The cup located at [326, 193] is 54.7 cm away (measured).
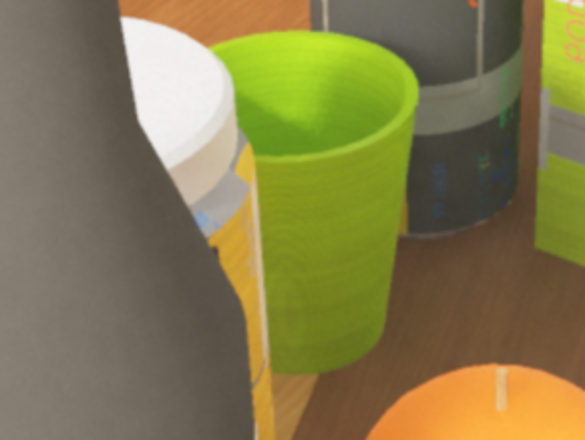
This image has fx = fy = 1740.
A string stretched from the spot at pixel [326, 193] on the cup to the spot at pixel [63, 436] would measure 23.7 cm.
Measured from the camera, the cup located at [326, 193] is 54.7 cm away.
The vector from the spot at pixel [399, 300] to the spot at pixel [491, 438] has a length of 18.3 cm.
